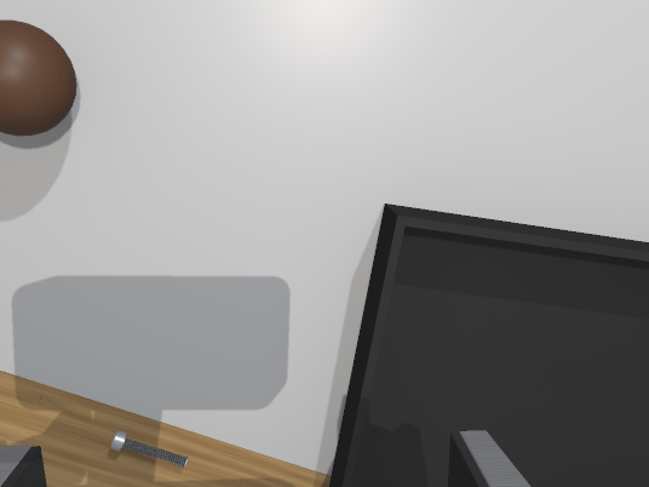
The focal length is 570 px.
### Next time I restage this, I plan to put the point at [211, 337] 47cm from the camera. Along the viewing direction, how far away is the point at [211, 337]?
22.9cm

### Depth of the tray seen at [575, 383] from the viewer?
24.4cm

